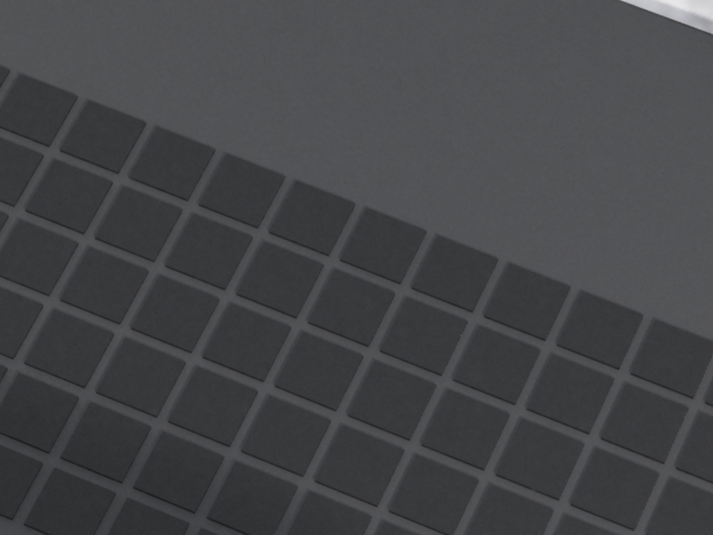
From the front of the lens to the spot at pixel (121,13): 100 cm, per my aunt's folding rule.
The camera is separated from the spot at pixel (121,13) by 100 cm.
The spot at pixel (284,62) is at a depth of 99.2 cm.
